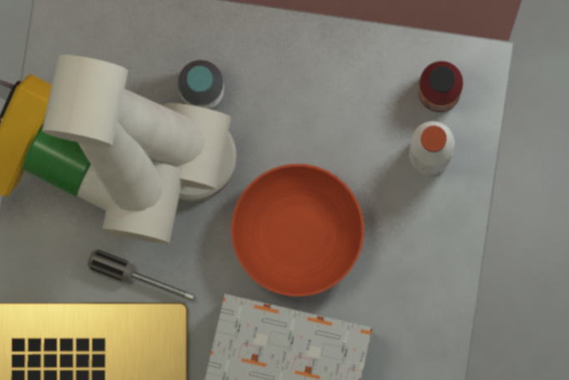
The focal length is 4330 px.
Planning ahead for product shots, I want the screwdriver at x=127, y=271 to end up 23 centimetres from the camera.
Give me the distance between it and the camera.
The screwdriver at x=127, y=271 sits about 513 centimetres away.
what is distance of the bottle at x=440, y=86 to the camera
The bottle at x=440, y=86 sits about 506 centimetres away.
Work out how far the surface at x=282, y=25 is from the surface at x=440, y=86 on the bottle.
~23 centimetres
